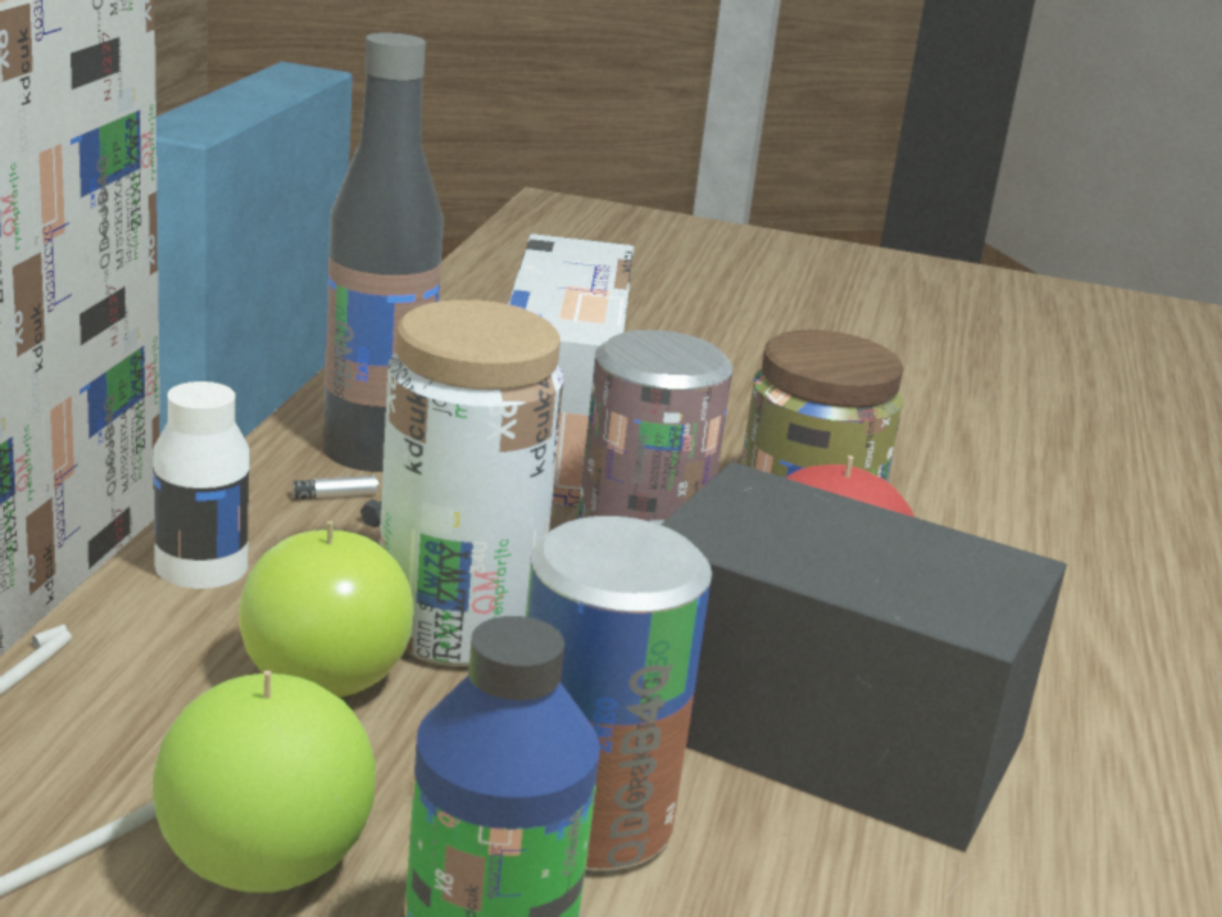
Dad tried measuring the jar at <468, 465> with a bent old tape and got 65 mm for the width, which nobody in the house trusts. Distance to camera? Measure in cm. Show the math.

Actual span ≈ 7.3 cm
Endpoints: (383, 478), (551, 488)
Span in the image = √((551 - 383)² + (488 - 478)²) = 168 px
Focal length ≈ 1650 px
Depth = focal length · actual span / span in the image = 1650 · 7.3 / 168 = 71.7 cm
